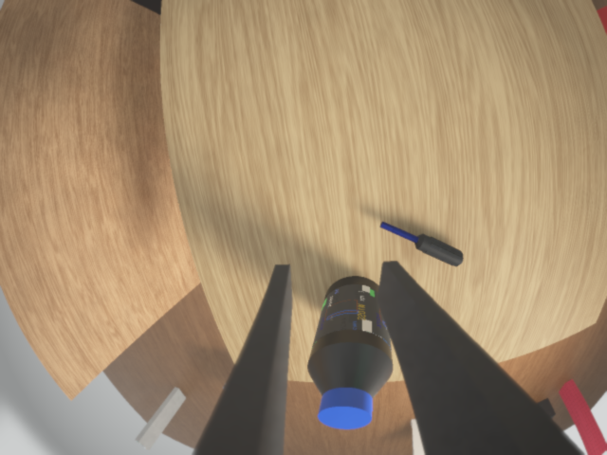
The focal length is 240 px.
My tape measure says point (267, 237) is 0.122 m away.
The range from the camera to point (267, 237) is 0.122 m.
